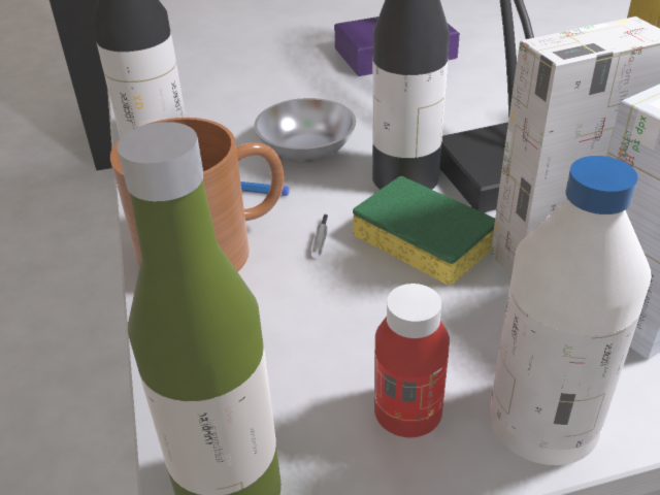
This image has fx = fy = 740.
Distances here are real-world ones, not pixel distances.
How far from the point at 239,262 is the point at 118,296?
Roughly 1093 mm in a straight line.

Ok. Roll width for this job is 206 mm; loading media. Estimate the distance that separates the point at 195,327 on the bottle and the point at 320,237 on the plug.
They're about 286 mm apart.

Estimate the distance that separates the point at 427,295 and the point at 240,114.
That's roughly 420 mm.

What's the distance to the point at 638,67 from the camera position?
I'd estimate 465 mm.

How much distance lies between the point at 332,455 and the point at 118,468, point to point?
That's roughly 923 mm.

